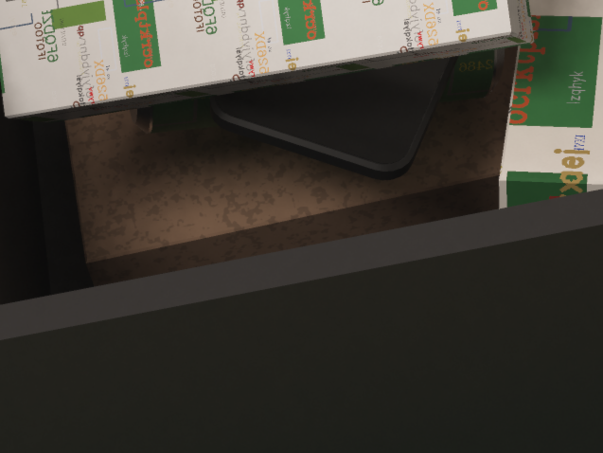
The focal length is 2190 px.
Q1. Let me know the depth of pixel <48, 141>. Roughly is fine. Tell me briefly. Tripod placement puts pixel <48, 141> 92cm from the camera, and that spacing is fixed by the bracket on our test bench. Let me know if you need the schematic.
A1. 92cm.

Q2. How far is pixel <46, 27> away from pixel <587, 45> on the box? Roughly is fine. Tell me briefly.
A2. 18cm

